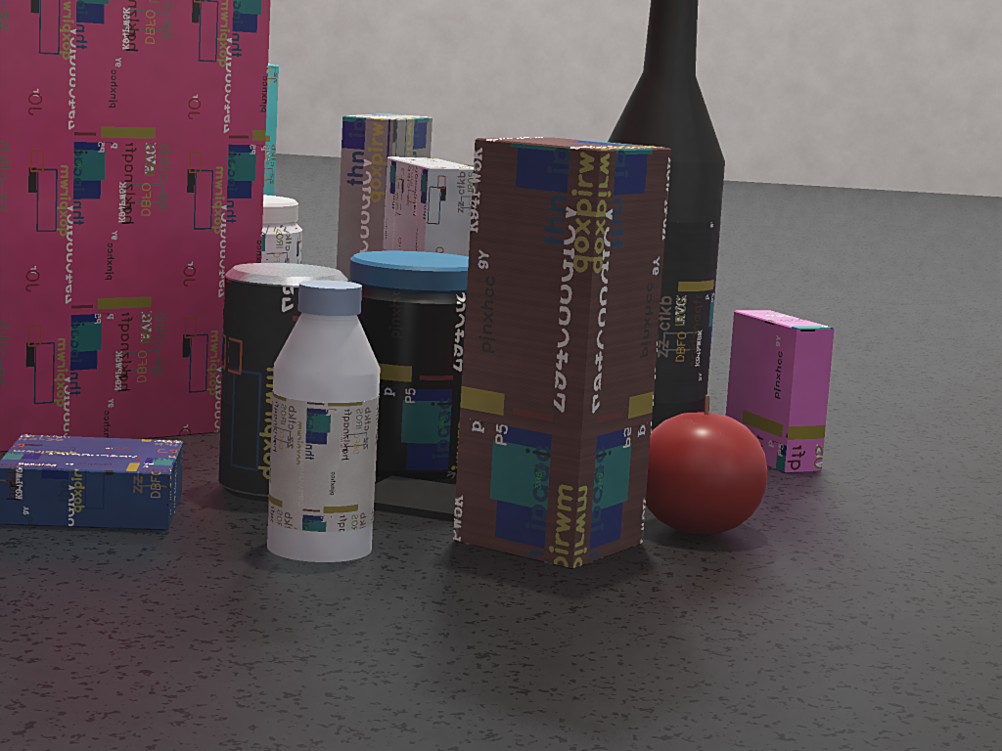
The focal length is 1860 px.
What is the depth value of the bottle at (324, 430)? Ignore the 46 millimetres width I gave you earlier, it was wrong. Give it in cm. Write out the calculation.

True span ≈ 5.0 cm
Endpoints: (272, 419), (377, 423)
Span in the image = √((377 - 272)² + (423 - 419)²) = 105 px
Depth = focal length × true span / span in the image = 1860 × 5.0 / 105 = 88.6 cm
